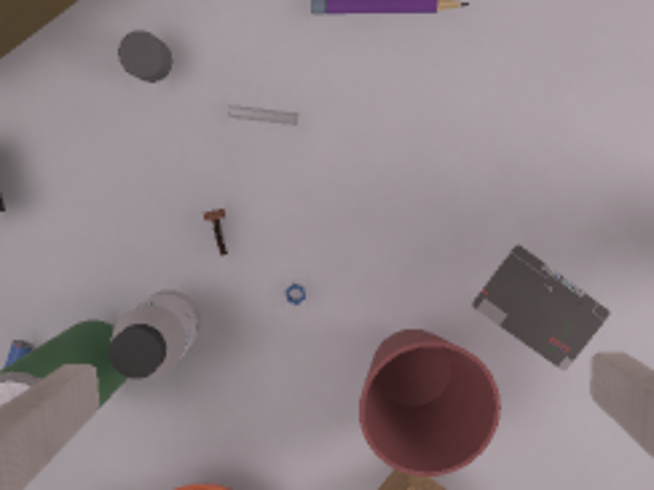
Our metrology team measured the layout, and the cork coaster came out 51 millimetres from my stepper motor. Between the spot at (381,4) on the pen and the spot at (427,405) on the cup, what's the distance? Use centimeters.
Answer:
27.2
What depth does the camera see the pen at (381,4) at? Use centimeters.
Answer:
46
